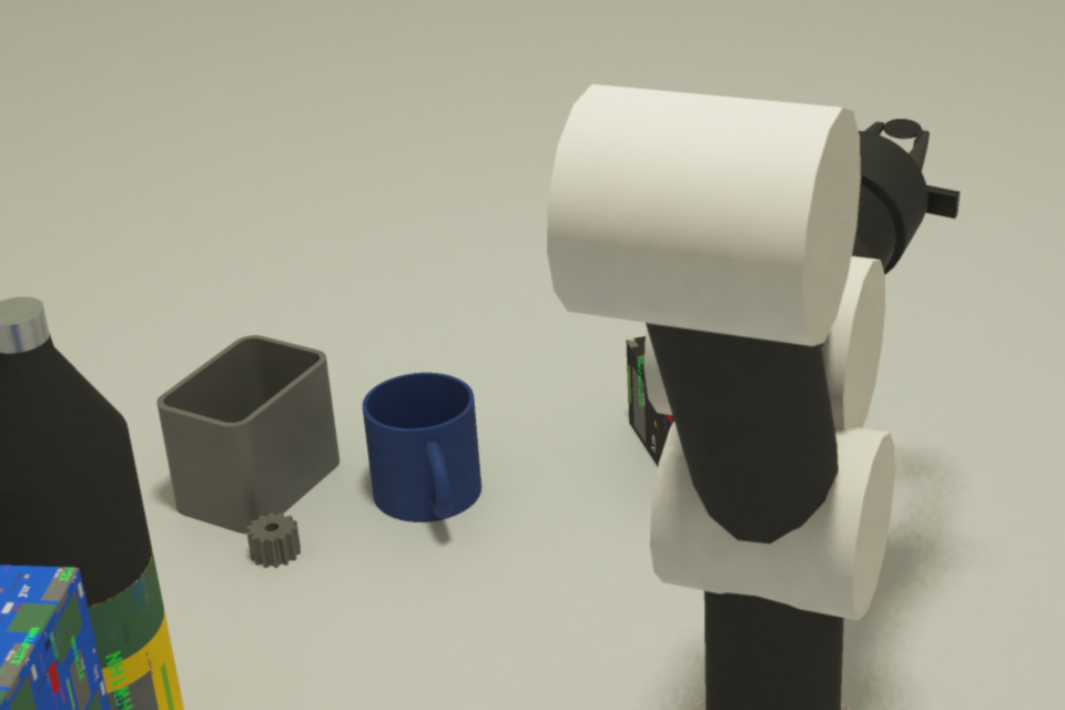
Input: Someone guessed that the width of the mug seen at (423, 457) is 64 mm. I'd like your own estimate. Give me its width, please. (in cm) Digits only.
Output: 7.6
